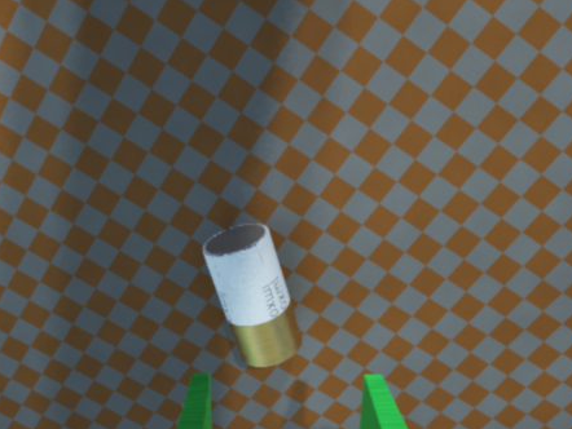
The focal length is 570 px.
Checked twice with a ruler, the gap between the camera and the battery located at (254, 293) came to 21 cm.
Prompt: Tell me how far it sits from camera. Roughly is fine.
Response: 21 cm.

